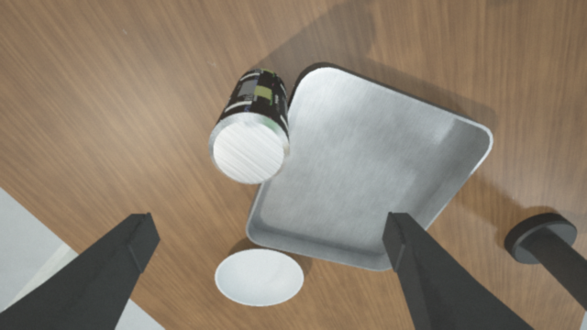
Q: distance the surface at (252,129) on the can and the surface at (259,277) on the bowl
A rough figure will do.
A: around 34 centimetres
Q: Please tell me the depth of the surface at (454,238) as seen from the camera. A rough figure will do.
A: around 42 centimetres
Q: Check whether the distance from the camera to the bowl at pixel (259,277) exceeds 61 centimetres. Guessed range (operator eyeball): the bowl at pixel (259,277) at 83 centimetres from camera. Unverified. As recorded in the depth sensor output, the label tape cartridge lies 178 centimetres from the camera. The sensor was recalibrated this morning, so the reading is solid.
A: no
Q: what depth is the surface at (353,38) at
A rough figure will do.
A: around 27 centimetres
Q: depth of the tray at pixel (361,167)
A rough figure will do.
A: around 34 centimetres
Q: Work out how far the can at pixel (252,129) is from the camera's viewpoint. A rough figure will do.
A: around 17 centimetres
